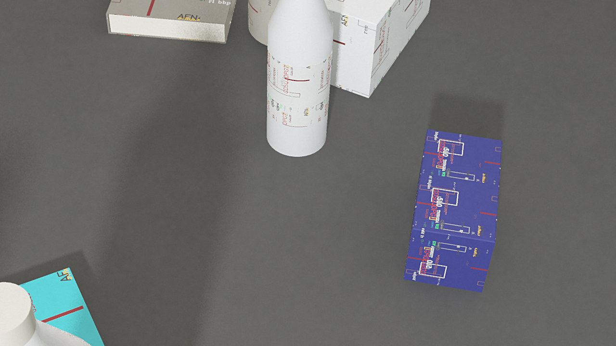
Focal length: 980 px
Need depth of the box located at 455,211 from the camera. 836 millimetres
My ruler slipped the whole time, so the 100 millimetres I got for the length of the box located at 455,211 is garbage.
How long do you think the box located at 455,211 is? 141 millimetres
